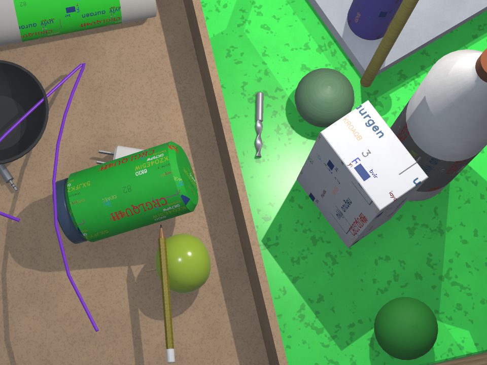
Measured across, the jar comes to 3 in.
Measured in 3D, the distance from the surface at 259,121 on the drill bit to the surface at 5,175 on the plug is 11.6 in.
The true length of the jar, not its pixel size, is 5.9 in.
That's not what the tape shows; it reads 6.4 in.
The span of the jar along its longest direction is 6.4 in.
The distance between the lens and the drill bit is 54.3 in.
